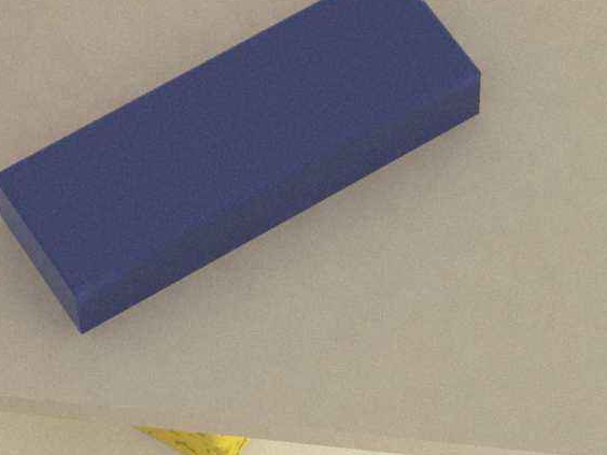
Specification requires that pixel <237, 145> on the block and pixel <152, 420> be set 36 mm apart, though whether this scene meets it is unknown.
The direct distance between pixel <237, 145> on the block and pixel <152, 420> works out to 64 mm.
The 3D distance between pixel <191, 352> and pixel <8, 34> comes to 96 mm.
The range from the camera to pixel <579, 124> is 739 mm.
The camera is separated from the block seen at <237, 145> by 715 mm.
